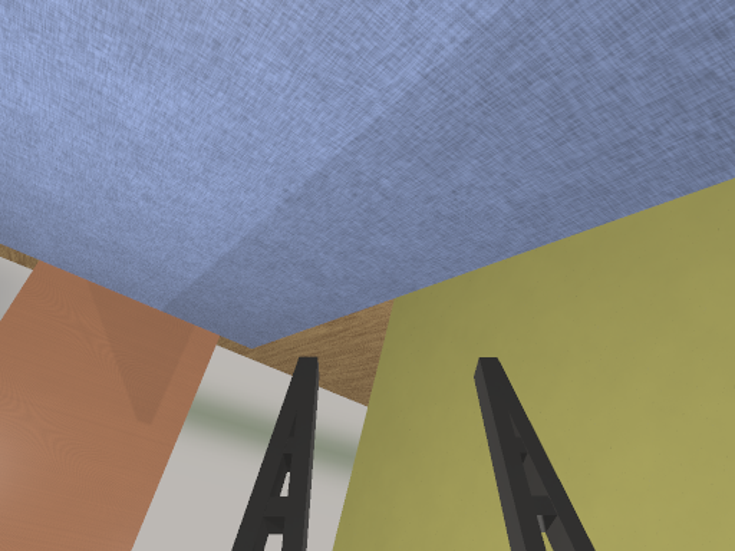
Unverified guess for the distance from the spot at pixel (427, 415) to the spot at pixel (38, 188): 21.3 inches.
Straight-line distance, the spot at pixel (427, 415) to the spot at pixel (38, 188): 27.6 inches.
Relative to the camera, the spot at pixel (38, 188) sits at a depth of 21.9 inches.
